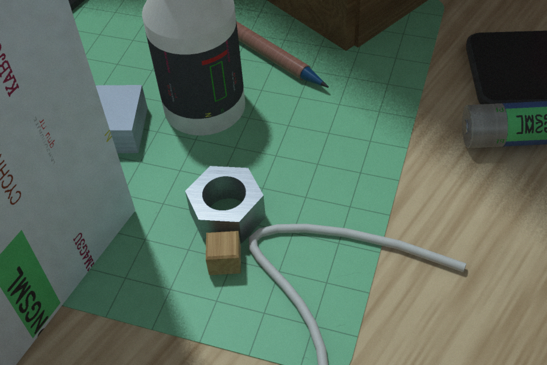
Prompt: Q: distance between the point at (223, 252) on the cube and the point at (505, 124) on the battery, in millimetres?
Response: 182 millimetres.

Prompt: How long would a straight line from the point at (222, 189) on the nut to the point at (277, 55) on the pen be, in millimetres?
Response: 119 millimetres.

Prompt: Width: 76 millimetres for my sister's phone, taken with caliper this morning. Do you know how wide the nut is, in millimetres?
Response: 43 millimetres.

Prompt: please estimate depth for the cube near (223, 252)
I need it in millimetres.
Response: 390 millimetres.

